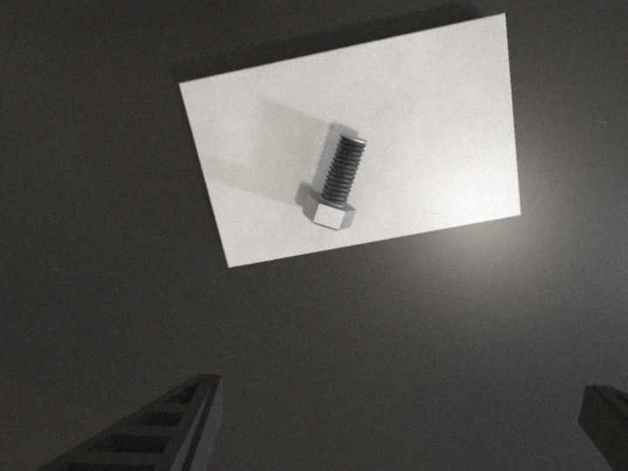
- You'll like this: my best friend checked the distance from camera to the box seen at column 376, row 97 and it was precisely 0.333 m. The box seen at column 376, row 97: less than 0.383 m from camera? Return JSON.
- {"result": true}
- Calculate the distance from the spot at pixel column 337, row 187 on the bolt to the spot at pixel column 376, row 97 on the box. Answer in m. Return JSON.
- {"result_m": 0.067}
